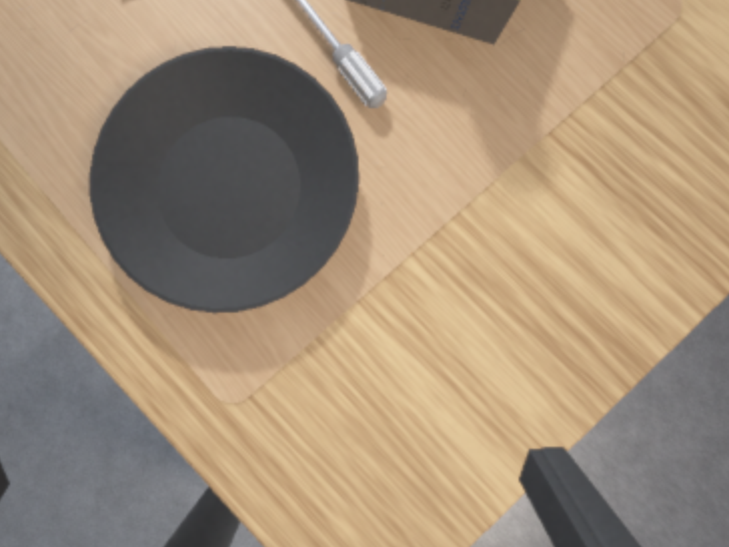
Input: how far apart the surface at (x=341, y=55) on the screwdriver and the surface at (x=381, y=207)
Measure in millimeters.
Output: approx. 104mm
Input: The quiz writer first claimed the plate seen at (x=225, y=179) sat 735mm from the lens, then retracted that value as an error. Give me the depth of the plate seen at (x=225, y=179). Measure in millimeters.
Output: approx. 311mm
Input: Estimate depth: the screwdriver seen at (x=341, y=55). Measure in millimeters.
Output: approx. 321mm
